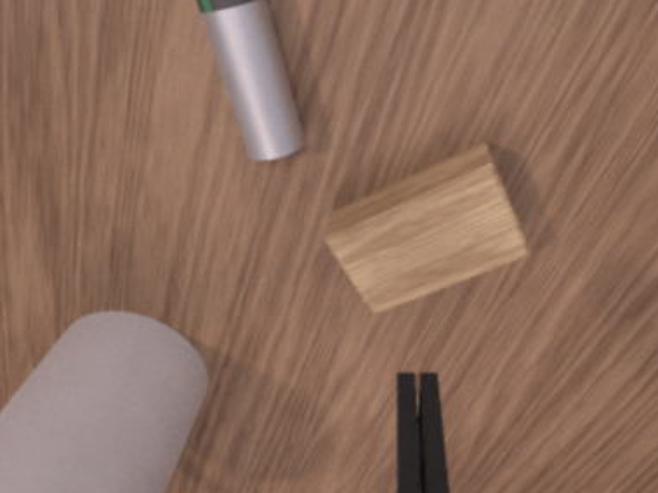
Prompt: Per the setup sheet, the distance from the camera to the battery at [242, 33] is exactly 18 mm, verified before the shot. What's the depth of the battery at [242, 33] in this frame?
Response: About 18 cm, going by the photo. Is 18 mm a typo?

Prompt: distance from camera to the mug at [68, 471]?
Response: The camera is 20 cm from the mug at [68, 471].

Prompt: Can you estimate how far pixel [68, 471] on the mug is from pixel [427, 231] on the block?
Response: I'd say 15.3 cm.

